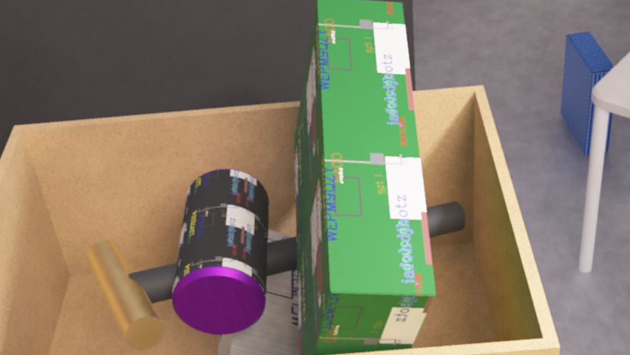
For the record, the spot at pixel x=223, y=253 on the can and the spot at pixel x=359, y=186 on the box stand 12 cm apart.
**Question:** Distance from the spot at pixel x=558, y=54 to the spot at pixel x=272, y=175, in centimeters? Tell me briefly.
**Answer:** Straight line: 187.3 cm.

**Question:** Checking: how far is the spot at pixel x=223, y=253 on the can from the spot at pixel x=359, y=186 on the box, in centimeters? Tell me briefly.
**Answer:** It comes to 12 cm.

